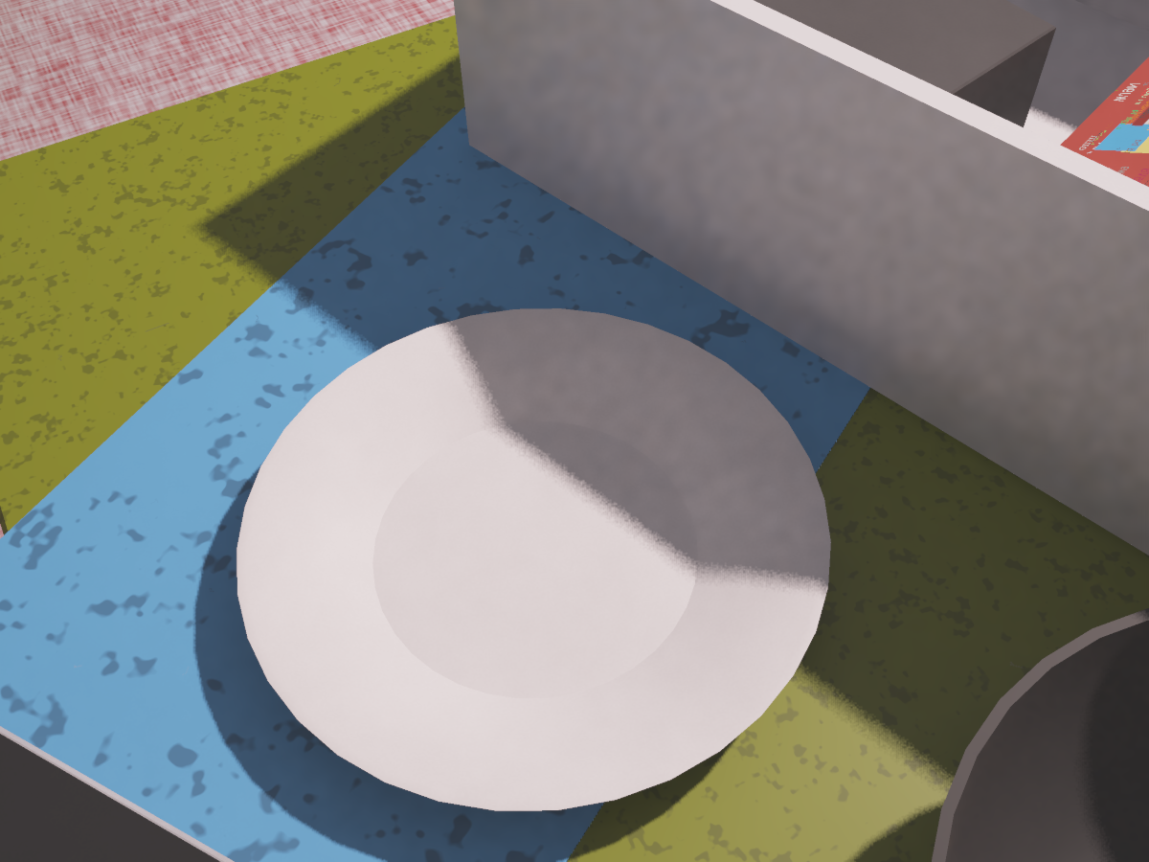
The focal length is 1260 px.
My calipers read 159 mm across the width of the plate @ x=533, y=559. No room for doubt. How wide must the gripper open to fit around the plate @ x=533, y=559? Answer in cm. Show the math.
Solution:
Actual size ≈ 15.9 cm (from the question)
Answer: 15.9 cm
